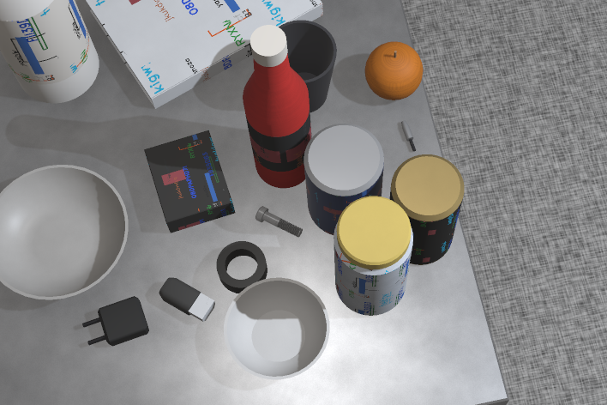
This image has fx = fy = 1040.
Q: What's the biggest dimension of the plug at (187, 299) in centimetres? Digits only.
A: 5.3
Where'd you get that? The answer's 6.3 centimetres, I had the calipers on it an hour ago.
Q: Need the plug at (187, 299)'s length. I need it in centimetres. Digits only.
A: 6.3
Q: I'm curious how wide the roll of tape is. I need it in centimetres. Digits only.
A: 5.6
